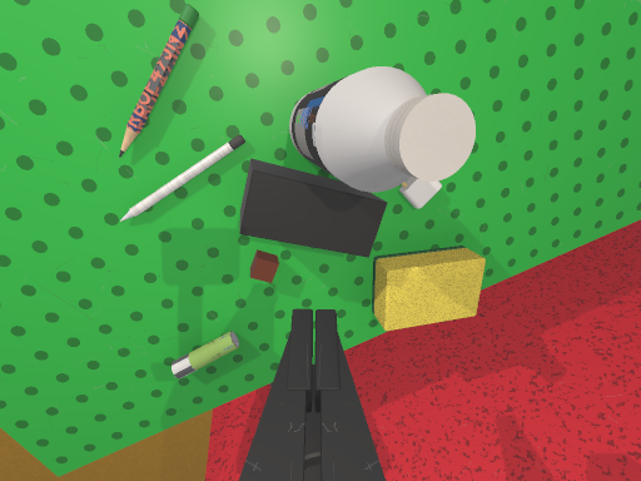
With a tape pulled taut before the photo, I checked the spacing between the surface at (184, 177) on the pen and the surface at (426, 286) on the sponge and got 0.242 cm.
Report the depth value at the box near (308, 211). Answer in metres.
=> About 0.225 m
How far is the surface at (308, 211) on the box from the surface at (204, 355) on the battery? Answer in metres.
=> About 0.188 m
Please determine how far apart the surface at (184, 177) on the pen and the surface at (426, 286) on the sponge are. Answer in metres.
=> 0.242 cm can't be right. It looks like about 0.242 m.
